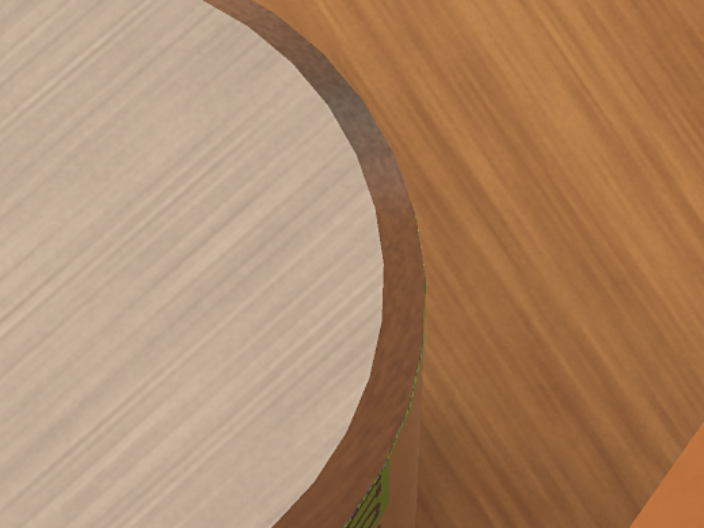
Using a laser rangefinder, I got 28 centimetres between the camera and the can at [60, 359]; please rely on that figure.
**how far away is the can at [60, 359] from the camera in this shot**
Using the given value, 28 centimetres.

